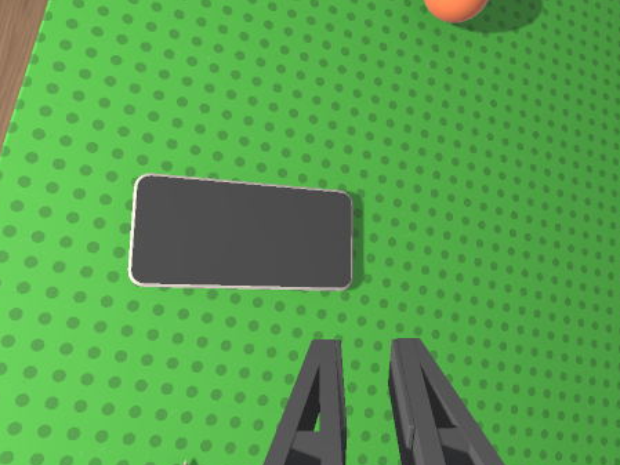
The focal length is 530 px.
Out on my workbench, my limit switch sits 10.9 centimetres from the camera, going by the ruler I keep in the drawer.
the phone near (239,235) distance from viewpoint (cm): 36.8
